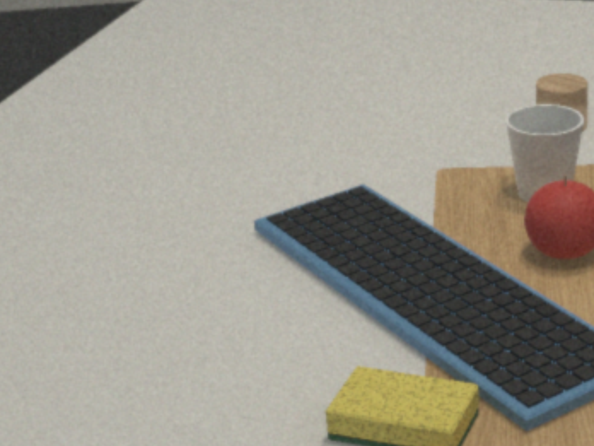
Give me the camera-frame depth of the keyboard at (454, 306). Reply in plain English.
46.9 inches, roughly.
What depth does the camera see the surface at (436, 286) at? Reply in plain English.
48.2 inches, roughly.
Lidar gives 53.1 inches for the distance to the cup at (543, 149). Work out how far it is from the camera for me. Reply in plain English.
53.1 inches from the camera.
